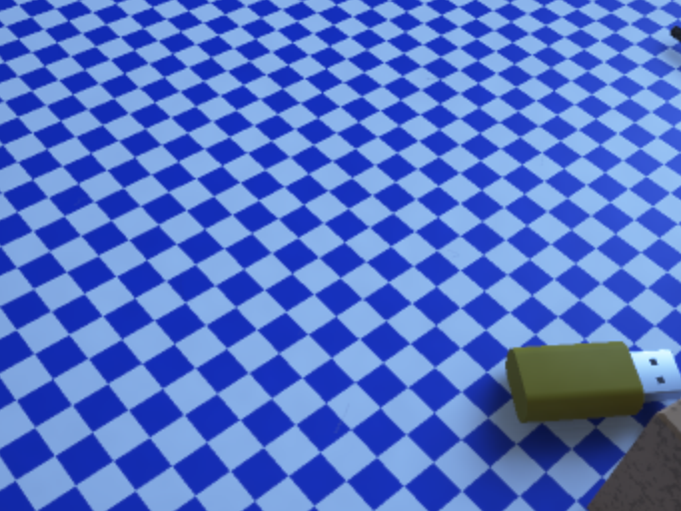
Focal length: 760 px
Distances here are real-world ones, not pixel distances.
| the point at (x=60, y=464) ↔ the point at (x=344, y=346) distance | 7 centimetres |
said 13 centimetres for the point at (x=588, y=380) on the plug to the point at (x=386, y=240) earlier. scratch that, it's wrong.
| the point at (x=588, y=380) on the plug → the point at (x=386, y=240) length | 7 centimetres |
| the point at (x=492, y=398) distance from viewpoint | 18 centimetres |
